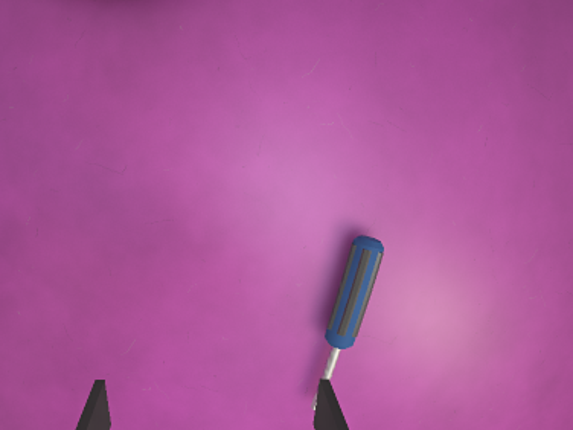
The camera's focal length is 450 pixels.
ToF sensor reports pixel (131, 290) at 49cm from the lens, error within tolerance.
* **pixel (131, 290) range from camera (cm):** 49
